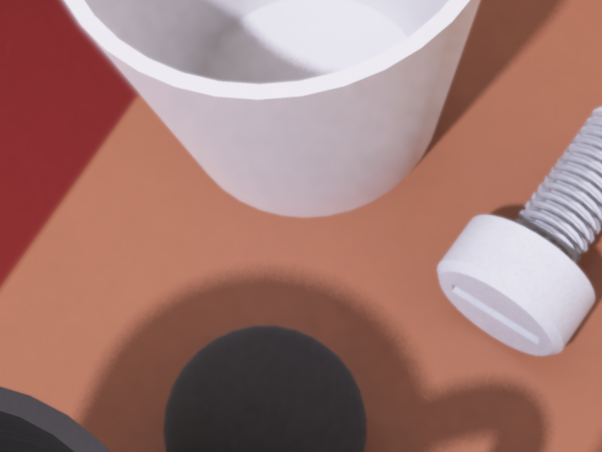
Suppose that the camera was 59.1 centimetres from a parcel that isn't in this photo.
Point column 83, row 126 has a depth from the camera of 129.5 centimetres.
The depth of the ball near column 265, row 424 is 24.2 centimetres.
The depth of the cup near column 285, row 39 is 31.7 centimetres.
